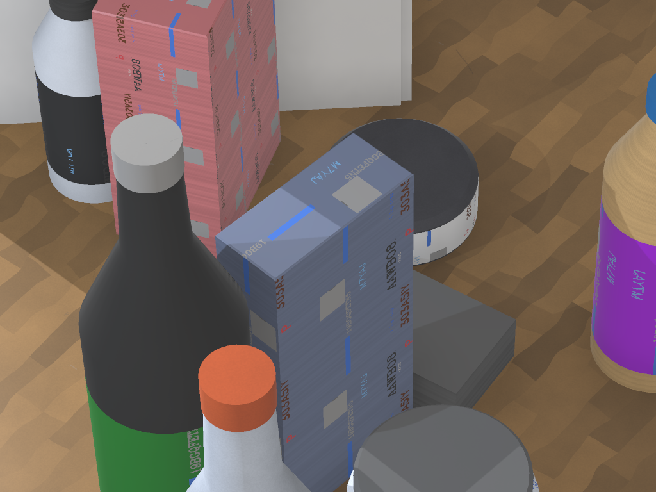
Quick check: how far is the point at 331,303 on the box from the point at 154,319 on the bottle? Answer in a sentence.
The distance from the point at 331,303 on the box to the point at 154,319 on the bottle is 0.12 m.
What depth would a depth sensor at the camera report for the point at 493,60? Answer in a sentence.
The camera is separated from the point at 493,60 by 1.64 m.
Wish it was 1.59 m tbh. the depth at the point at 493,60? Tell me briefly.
The depth of the point at 493,60 is 1.64 m.
